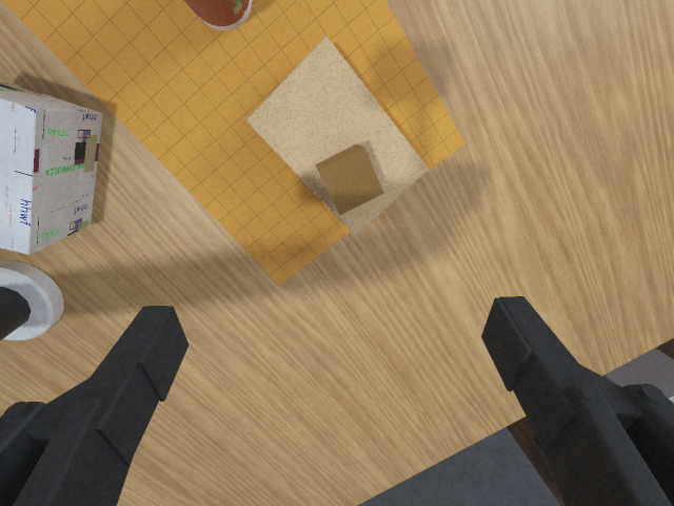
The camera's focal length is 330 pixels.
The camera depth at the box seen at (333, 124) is 29 centimetres.
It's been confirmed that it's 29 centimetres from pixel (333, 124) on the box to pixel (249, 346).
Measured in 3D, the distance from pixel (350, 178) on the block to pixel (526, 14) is 25 centimetres.
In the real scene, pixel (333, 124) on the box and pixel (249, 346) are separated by 29 centimetres, point to point.
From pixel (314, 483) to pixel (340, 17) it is 63 centimetres.
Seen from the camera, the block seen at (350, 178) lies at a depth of 26 centimetres.
